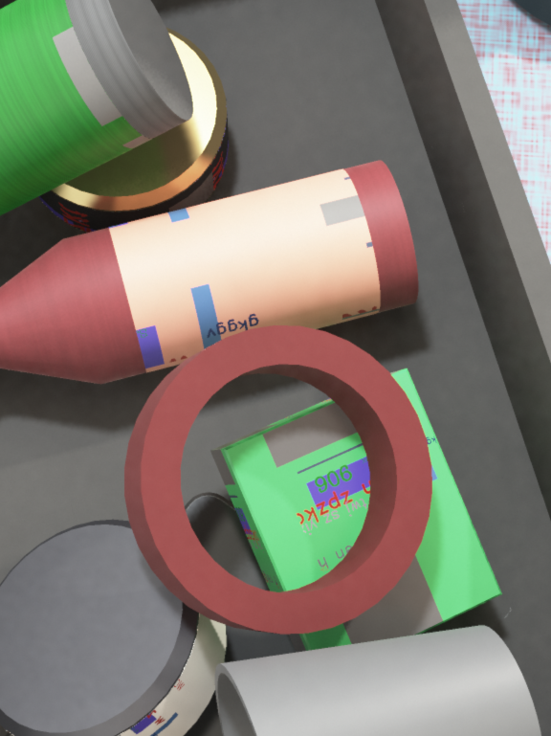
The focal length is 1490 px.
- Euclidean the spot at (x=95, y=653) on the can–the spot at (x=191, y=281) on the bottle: 14 cm
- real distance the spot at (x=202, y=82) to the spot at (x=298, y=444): 16 cm
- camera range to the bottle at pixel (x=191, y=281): 54 cm
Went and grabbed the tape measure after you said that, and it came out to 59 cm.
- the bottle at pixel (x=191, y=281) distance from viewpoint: 59 cm
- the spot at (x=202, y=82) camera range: 64 cm
